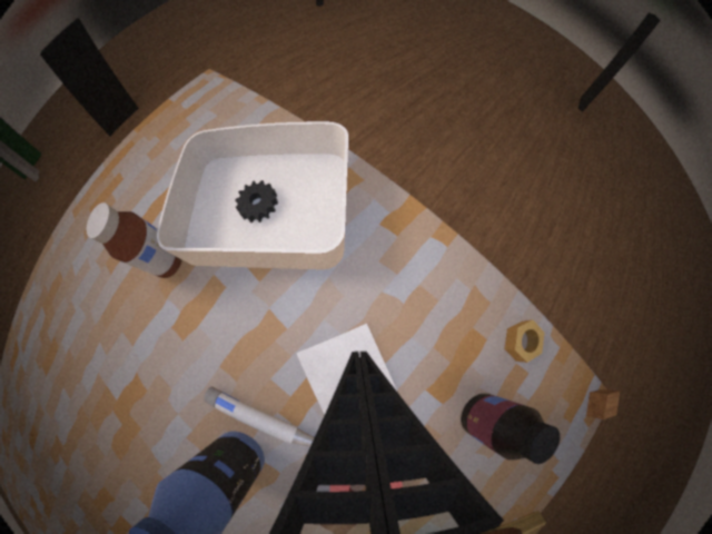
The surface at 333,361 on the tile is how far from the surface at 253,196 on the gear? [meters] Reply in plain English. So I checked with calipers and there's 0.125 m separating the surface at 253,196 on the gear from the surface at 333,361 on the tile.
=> According to the information above, 0.125 m.
